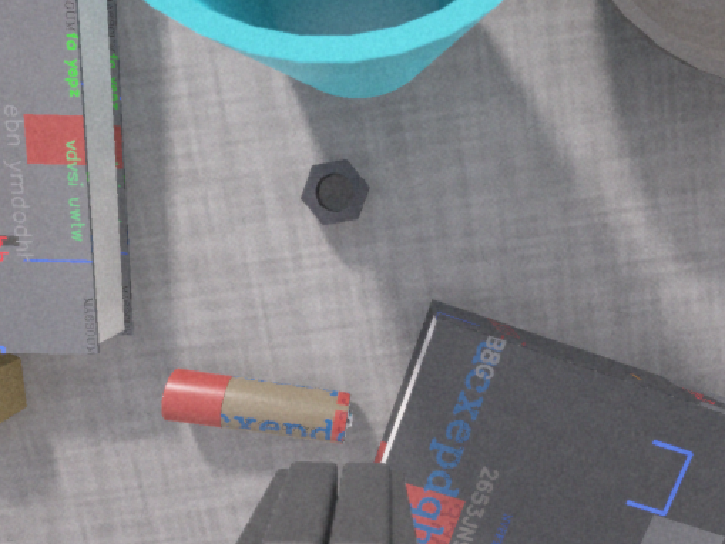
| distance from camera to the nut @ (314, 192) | 5.5 in. |
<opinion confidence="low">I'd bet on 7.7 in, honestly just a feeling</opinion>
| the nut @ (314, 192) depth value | 5.5 in. |
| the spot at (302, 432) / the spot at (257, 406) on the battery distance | 0.6 in. |
